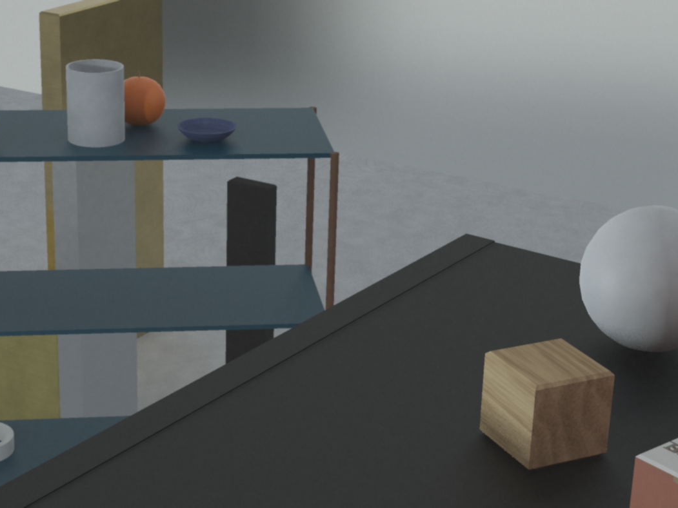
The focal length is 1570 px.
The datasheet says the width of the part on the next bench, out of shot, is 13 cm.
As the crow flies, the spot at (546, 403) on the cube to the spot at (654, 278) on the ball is 9 cm.
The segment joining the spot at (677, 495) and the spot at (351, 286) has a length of 392 cm.
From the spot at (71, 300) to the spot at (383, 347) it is 167 cm.
